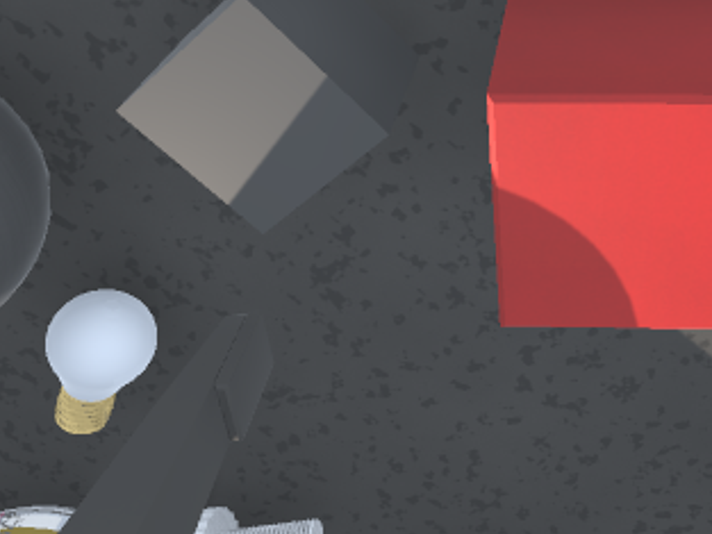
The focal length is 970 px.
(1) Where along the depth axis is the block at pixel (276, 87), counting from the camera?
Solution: 0.195 metres
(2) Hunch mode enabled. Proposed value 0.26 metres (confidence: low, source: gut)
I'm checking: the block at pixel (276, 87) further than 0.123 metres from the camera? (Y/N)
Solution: Y
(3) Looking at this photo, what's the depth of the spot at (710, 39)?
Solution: 0.17 metres
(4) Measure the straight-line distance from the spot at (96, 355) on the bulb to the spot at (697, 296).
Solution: 0.157 metres
